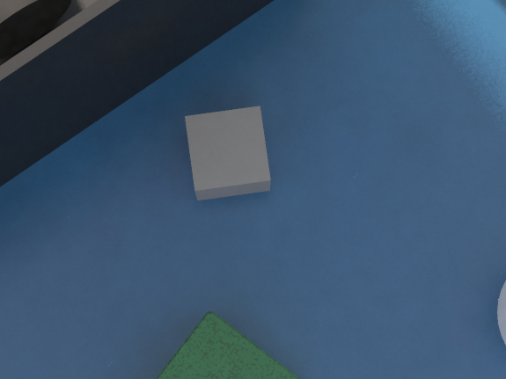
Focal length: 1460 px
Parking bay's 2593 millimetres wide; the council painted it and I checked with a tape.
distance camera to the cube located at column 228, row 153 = 720 millimetres
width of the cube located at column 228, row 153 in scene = 37 millimetres
